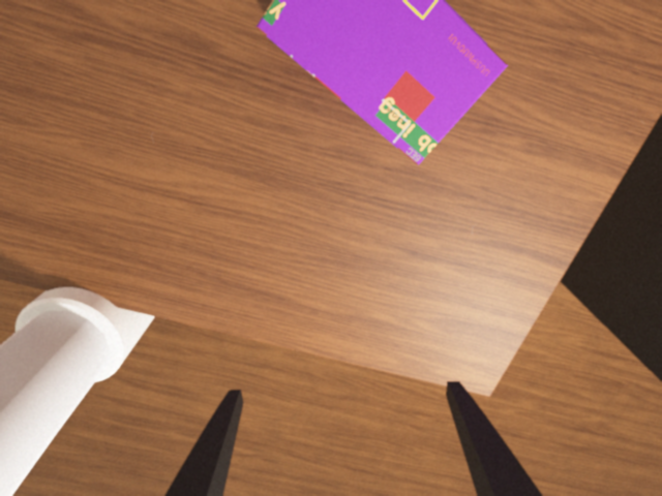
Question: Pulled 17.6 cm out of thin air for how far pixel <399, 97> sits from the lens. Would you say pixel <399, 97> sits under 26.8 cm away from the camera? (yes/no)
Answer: yes

